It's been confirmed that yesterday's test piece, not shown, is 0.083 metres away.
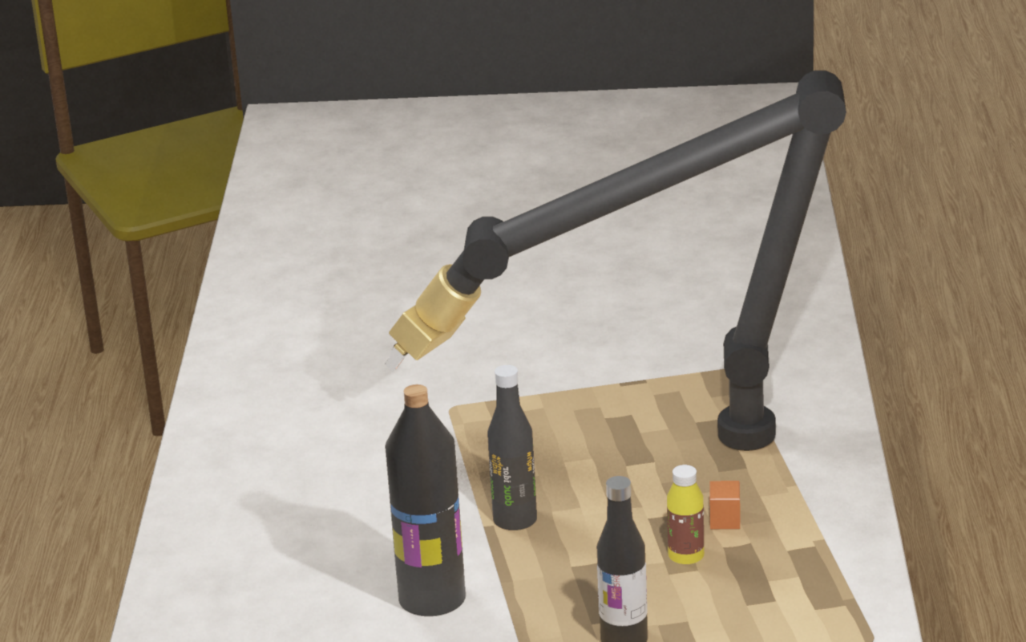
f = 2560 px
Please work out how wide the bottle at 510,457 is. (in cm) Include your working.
Distance: about 338.3 cm
Edges: (488, 449), (532, 446)
Apparent span = sqrt((532 - 488)^2 + (449 - 446)^2) = 44 px
True span = distance * apparent span / focal length = 338.3 * 44 / 2560 = 5.8 cm
